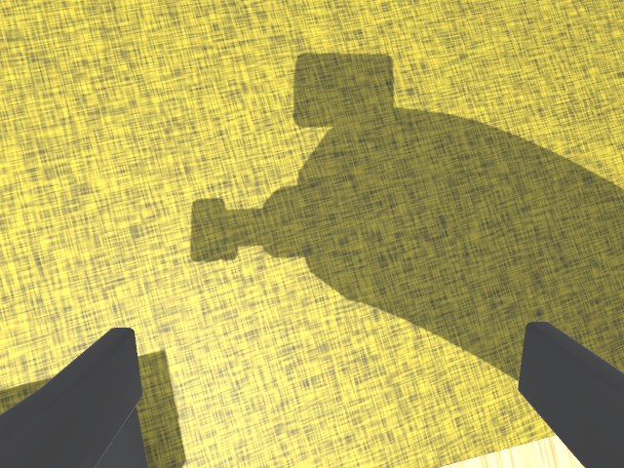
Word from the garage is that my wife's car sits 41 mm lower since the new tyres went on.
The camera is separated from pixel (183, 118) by 221 mm.
